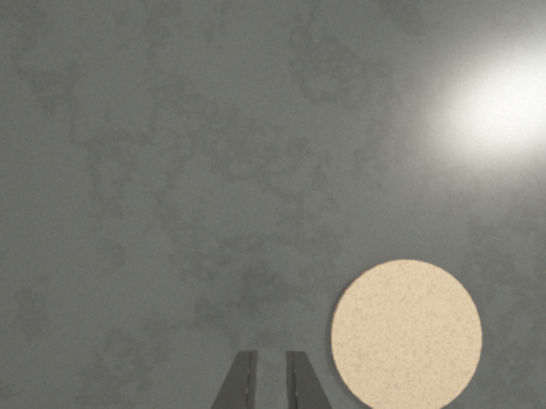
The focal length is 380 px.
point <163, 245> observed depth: 24.1 centimeters
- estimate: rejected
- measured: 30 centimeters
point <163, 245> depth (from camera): 30 centimeters
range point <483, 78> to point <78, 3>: 34 centimeters
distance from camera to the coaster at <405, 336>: 30.3 centimeters
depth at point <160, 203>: 30.2 centimeters
